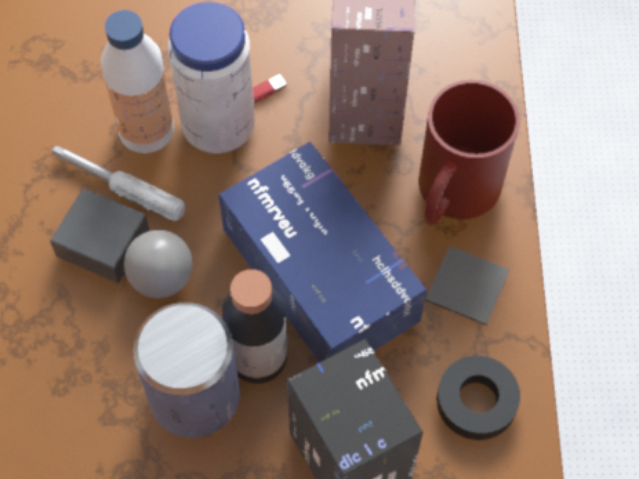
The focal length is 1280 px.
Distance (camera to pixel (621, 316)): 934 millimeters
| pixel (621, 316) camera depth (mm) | 934 |
